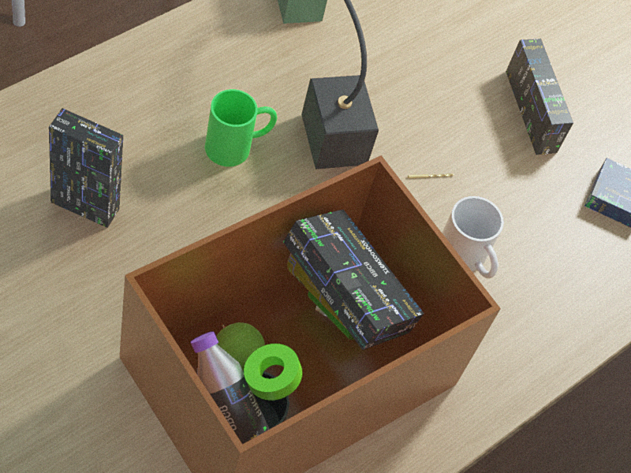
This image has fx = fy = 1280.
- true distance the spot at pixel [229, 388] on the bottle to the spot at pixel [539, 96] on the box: 0.74 m
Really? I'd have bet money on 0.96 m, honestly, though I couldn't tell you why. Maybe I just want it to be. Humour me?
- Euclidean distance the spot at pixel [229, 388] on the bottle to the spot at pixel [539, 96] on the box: 0.74 m
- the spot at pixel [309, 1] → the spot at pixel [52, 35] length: 1.14 m
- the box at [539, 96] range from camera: 1.96 m
